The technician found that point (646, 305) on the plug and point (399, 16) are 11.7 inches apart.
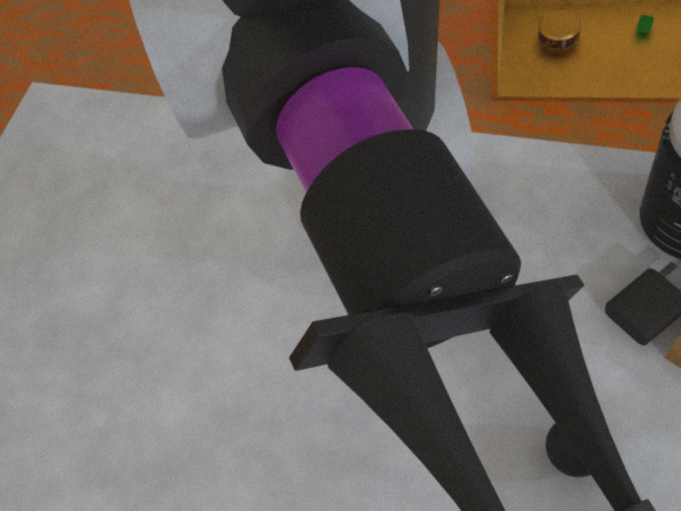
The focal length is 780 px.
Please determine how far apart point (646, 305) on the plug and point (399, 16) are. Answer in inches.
11.7 inches
